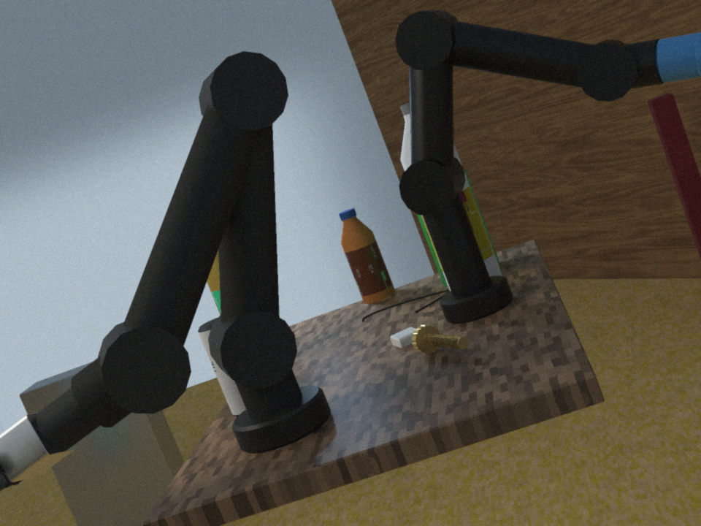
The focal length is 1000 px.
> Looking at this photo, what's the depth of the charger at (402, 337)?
1.391 metres
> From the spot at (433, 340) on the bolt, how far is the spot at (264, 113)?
0.366 metres
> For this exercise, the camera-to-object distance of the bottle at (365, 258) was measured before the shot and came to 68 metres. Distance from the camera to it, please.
I think there's been a mix-up: it looks like 1.778 metres, not 68 metres.
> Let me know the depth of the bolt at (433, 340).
1.281 metres
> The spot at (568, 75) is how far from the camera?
1.339 metres
